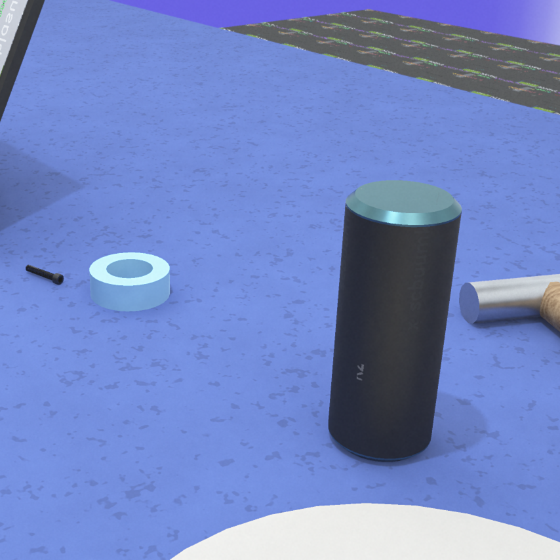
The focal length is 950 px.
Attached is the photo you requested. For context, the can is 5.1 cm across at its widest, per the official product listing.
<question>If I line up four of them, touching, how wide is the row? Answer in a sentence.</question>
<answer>It works out to 20.4 cm.</answer>
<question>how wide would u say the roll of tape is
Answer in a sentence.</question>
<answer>The roll of tape measures 5.3 cm across.</answer>
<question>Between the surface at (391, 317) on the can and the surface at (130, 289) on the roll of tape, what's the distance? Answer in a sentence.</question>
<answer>The vector from the surface at (391, 317) on the can to the surface at (130, 289) on the roll of tape has a length of 22.5 cm.</answer>
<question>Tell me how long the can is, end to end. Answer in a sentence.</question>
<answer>The span of the can along its longest direction is 13.8 cm.</answer>
